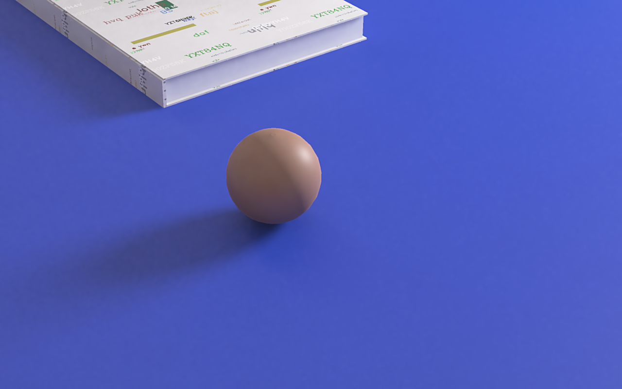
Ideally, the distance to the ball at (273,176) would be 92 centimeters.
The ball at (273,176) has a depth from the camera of 51.1 centimeters.
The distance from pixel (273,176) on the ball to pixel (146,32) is 19.1 centimeters.
